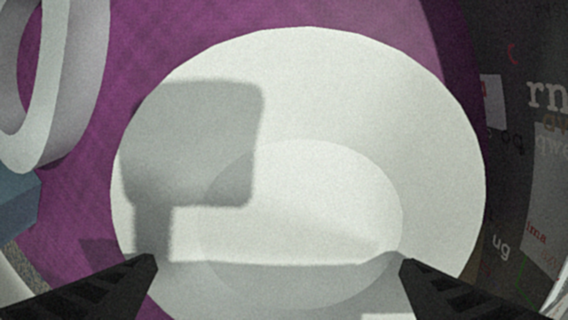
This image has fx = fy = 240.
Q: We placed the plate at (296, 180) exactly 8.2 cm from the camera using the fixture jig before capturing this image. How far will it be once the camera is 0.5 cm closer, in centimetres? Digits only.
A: 7.7
